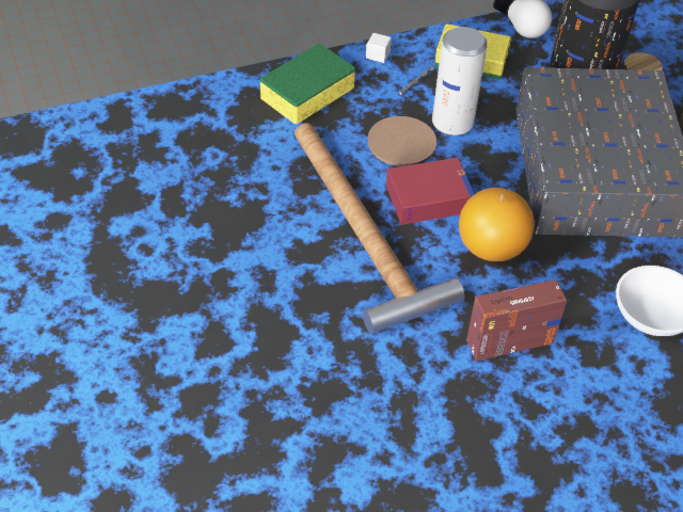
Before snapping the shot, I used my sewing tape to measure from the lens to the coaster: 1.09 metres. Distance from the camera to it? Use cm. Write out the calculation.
Distance from the camera ≈ 109.0 cm (your figure)
No estimate is needed, so the answer is 109.0 cm.
